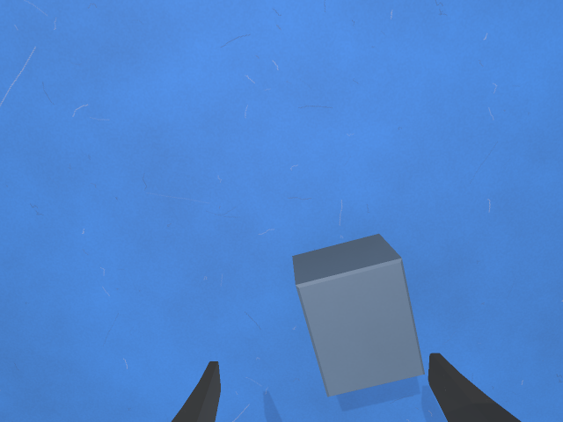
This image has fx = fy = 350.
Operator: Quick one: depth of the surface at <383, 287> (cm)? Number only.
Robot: 10.4
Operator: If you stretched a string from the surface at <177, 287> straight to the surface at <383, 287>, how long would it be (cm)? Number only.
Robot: 7.5
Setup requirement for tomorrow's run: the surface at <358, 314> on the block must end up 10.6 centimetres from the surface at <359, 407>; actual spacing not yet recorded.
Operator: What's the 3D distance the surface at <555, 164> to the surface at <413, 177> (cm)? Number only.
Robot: 5
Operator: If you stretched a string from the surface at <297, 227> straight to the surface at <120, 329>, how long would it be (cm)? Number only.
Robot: 8
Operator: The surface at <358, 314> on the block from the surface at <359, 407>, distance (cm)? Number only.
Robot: 6.4
